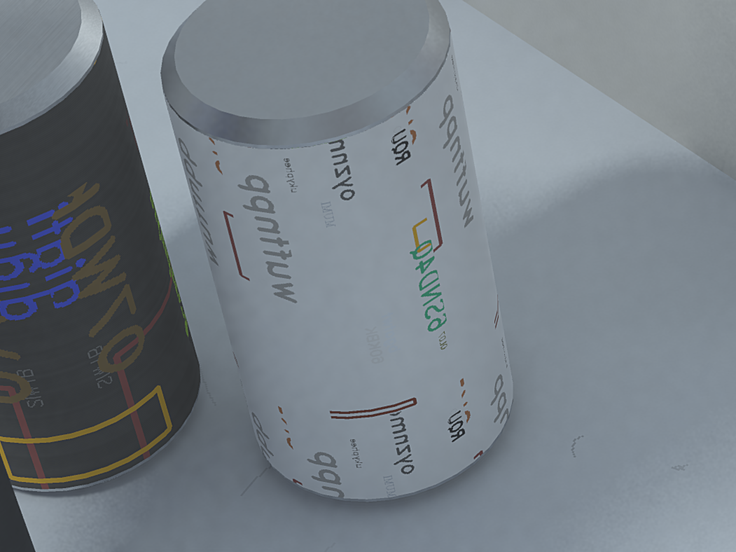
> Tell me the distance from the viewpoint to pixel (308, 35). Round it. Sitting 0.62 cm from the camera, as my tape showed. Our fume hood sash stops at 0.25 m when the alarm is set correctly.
Roughly 0.62 m. The 0.62 cm figure must have the wrong number or unit.
